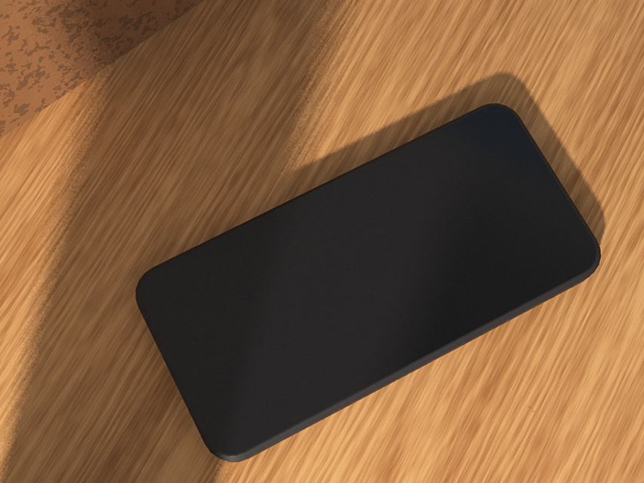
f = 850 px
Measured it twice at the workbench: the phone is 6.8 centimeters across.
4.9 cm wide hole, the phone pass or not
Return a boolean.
False
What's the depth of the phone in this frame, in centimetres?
About 27.3 cm
